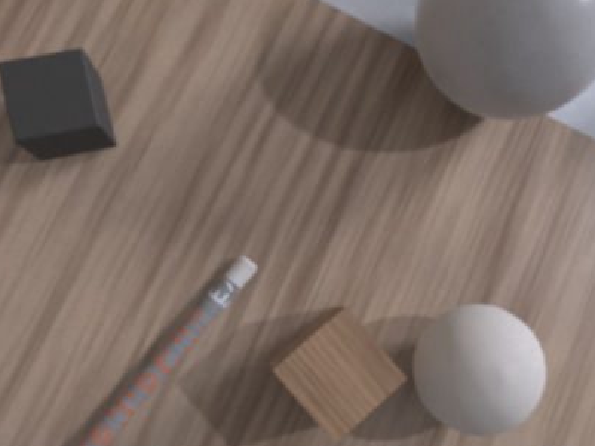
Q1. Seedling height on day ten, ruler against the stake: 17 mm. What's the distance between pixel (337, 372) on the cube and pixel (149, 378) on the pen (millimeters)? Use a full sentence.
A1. The straight-line distance between pixel (337, 372) on the cube and pixel (149, 378) on the pen is 63 mm.

